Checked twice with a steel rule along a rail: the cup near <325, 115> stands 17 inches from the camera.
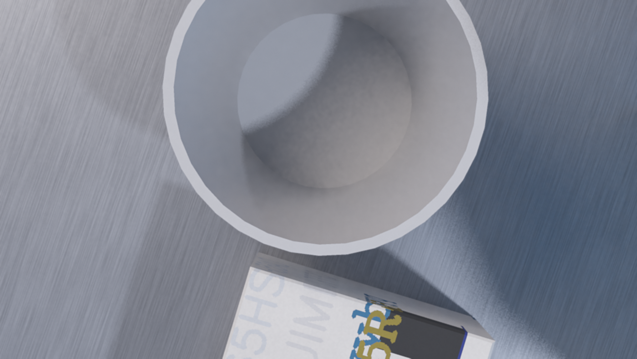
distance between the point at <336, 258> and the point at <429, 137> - 2 inches
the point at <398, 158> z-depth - 17 inches
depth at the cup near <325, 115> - 17 inches
